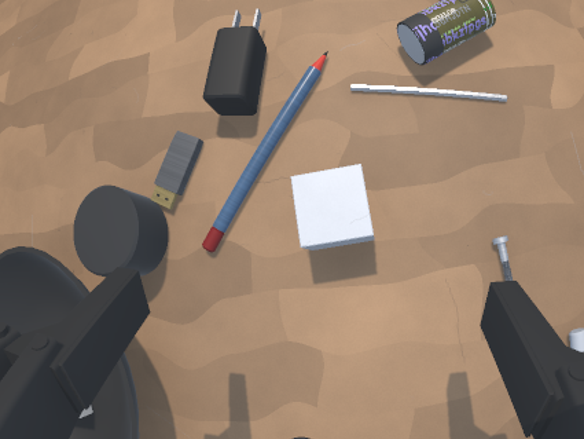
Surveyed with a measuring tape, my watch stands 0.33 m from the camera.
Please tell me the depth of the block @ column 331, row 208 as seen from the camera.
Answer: roughly 0.156 m
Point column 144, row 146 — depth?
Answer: roughly 0.215 m
